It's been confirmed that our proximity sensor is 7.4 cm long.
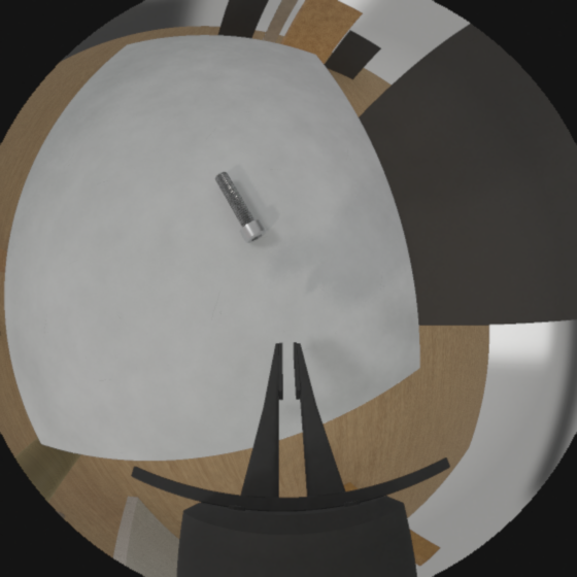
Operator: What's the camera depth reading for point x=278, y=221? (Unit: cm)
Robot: 17 cm
